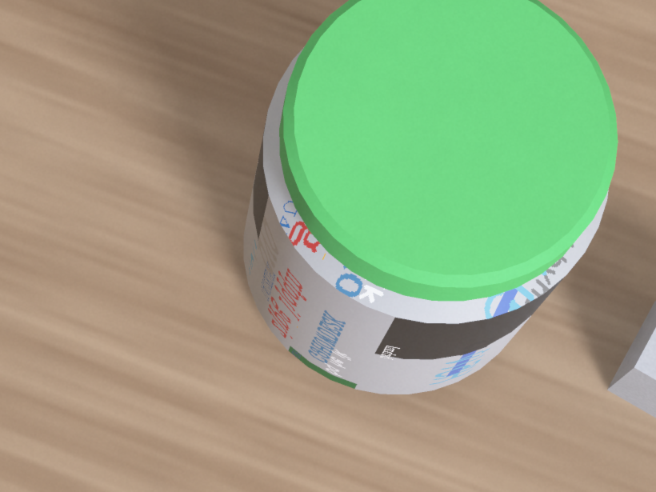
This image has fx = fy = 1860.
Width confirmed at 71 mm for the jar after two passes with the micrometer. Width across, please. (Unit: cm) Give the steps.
Actual size = 7.1 cm (from the question)
Answer: 7.1 cm
